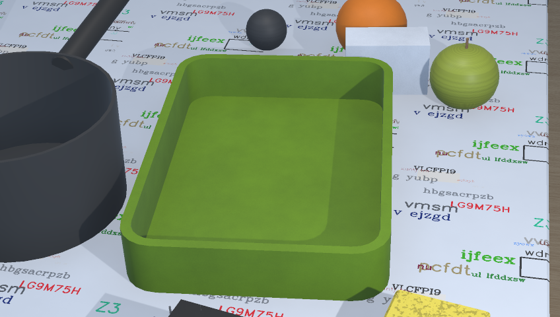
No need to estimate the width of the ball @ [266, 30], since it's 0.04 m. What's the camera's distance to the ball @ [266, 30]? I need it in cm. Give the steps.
True size ≈ 4.0 cm (from the question)
Opposite edges: (252, 15), (280, 43)
Size in the image = sqrt((280 - 252)^2 + (43 - 15)^2) = 40 px
Focal length ≈ 1000 px
Distance = focal length * true size / size in the image = 1000 * 4.0 / 40 = 100.0 cm
